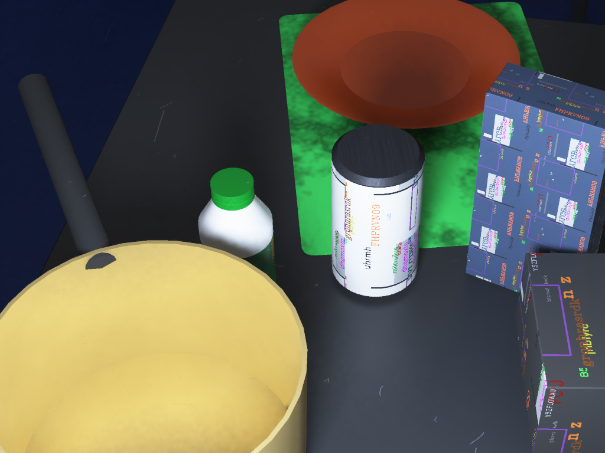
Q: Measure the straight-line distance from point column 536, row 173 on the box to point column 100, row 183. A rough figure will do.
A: 38 centimeters
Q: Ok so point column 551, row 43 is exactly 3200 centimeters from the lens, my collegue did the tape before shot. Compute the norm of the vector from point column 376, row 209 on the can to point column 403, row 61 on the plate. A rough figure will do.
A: 31 centimeters
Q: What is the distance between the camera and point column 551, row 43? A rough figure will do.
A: That 3200 centimeters doesn't fit this picture. I'd estimate 112 centimeters.
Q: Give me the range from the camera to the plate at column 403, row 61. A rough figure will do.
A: 109 centimeters
